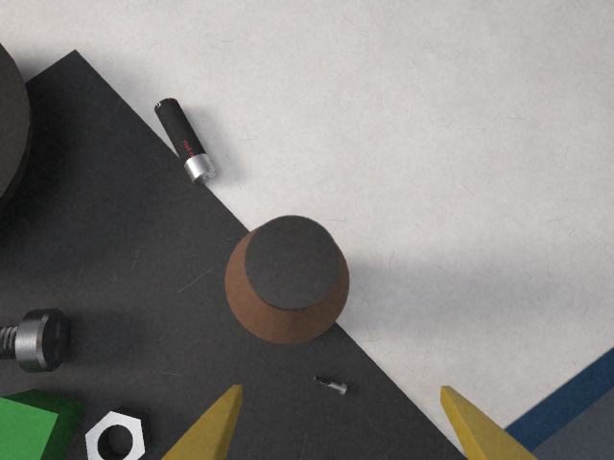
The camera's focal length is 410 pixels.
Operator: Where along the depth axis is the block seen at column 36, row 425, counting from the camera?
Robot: about 228 millimetres
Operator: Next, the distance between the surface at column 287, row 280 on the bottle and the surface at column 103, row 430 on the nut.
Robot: about 195 millimetres
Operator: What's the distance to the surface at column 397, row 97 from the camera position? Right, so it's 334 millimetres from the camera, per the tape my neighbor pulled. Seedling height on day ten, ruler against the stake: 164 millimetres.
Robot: 334 millimetres
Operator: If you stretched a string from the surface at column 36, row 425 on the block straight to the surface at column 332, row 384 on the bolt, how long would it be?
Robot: about 173 millimetres
